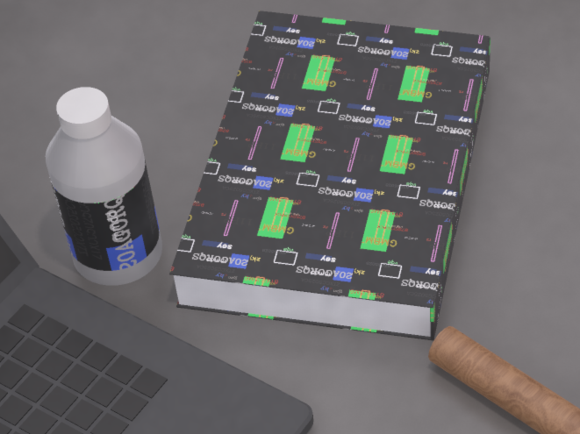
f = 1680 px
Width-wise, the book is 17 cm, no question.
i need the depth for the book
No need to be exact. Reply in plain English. Depth: 109 cm.
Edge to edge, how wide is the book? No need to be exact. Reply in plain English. I'll go with the given 17 cm.
